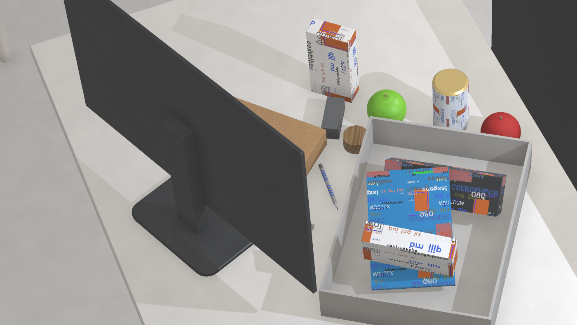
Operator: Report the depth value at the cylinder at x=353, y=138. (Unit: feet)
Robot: 12.8 ft
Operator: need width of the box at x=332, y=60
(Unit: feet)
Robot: 0.3 ft
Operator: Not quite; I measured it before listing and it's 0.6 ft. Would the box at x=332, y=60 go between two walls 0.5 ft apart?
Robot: No
